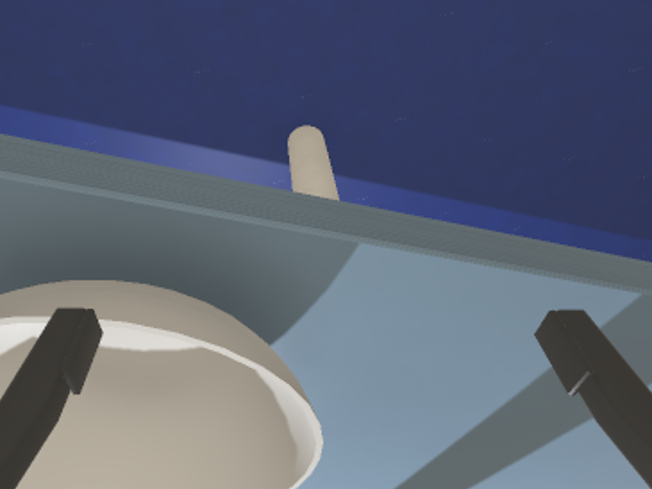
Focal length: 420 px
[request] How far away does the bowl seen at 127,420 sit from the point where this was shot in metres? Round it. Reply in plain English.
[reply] The camera is separated from the bowl seen at 127,420 by 0.25 meters.
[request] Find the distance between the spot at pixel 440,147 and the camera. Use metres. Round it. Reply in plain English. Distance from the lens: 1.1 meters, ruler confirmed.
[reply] The depth of the spot at pixel 440,147 is 1.1 meters.
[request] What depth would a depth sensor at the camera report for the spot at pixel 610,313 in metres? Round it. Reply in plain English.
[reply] Measured from the camera, the spot at pixel 610,313 is 0.25 meters away.
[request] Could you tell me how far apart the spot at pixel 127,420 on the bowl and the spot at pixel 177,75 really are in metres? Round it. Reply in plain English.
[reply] The spot at pixel 127,420 on the bowl and the spot at pixel 177,75 are 0.83 meters apart.
